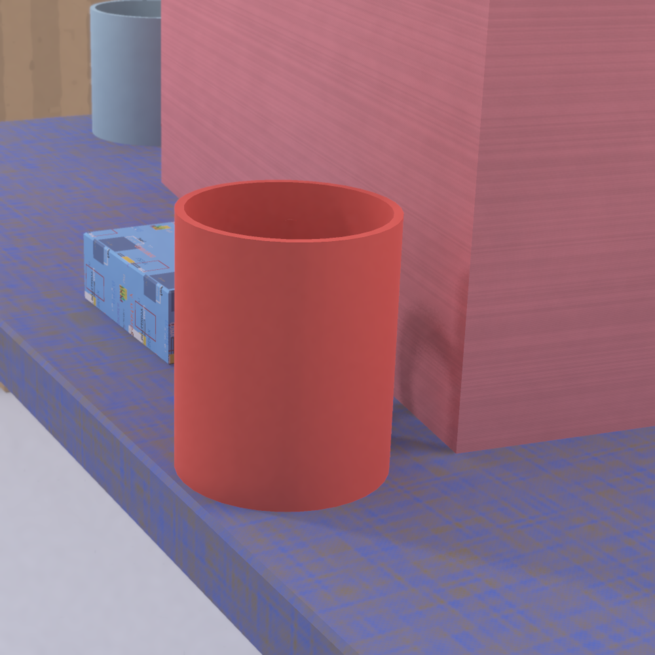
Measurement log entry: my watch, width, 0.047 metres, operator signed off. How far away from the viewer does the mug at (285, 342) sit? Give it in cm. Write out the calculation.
True size ≈ 7.1 cm
Endpoints: (174, 345), (395, 345)
Size in pixels = 395 - 174 = 221 px
Focal length ≈ 1470 px
Distance = focal length · true size / size in pixels = 1470 · 7.1 / 221 = 47.2 cm
